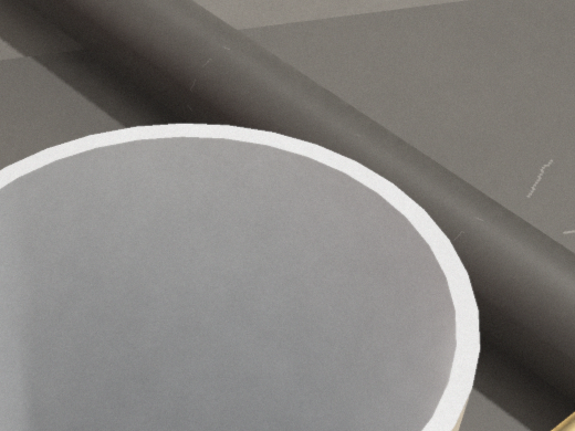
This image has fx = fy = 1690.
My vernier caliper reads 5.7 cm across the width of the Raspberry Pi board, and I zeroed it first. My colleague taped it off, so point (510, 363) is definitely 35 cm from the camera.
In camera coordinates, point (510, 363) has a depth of 35 cm.
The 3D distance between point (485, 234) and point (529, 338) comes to 2.3 cm.
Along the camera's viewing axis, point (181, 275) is 26.3 cm out.
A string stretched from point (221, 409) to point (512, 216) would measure 9.5 cm.
